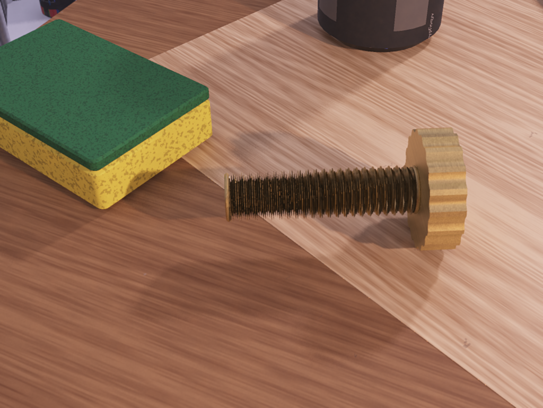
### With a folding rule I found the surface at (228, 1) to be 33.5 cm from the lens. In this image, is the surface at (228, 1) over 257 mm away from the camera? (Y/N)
Y

